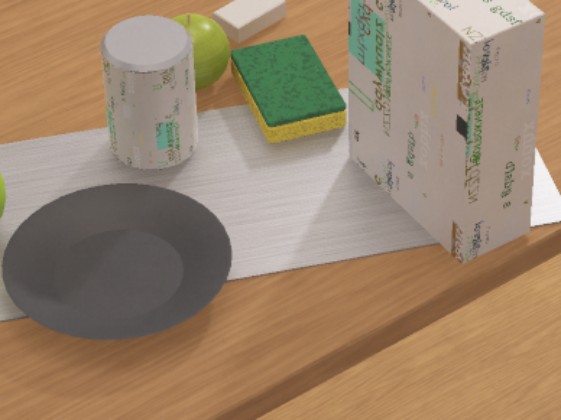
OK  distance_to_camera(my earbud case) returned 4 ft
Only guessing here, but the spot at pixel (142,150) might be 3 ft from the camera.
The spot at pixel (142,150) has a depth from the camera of 6 ft.
